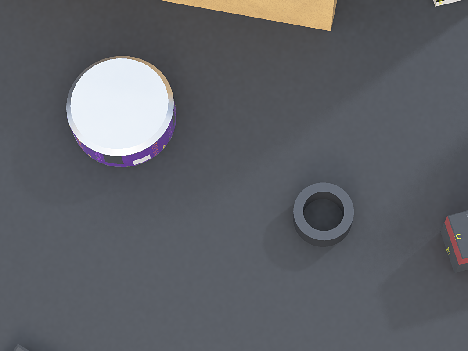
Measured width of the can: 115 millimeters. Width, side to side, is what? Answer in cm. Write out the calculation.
True size ≈ 11.5 cm, as given
So the width is 11.5 cm.
